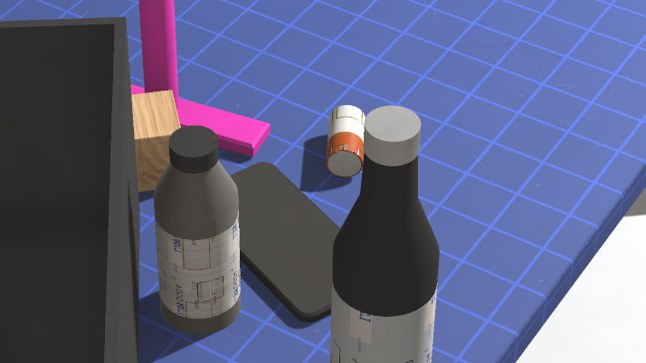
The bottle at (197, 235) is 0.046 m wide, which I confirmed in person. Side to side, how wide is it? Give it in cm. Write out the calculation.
True span = 4.6 cm (given)
No estimate is needed, so the answer is 4.6 cm.
